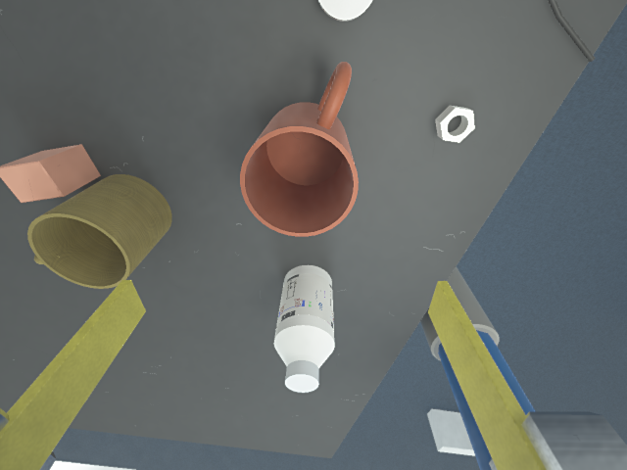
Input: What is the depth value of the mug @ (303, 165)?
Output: about 264 mm
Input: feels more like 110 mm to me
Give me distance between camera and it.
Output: about 264 mm
